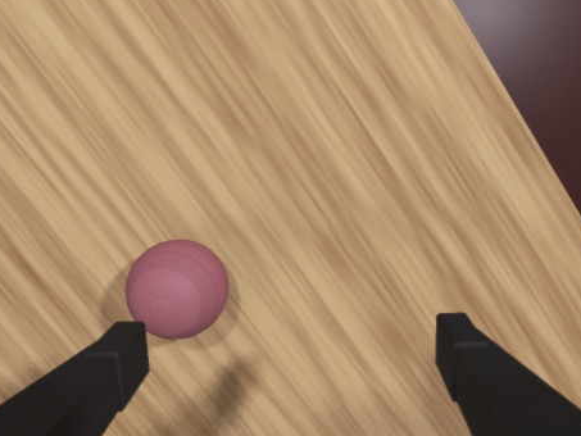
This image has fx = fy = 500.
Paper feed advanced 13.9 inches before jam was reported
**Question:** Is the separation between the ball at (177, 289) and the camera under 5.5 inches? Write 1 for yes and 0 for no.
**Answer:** 0

